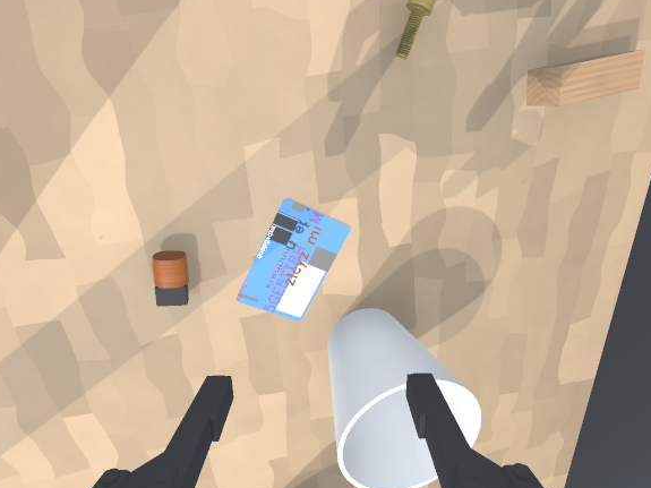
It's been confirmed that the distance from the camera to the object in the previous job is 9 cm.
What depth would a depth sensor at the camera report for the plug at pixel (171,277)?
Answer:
23 cm
